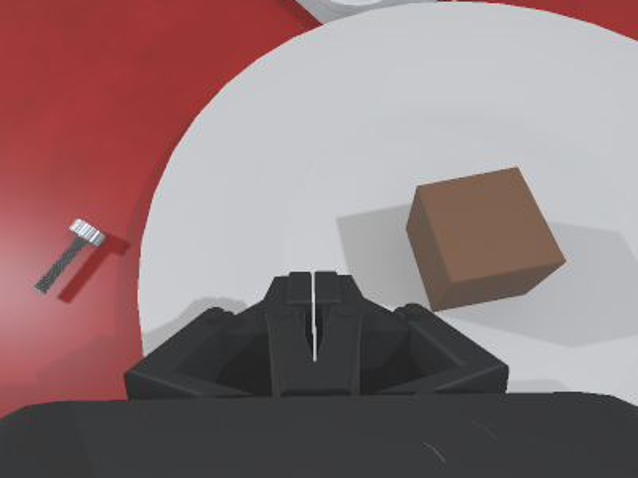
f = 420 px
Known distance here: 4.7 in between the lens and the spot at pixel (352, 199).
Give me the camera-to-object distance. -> 4.7 in.
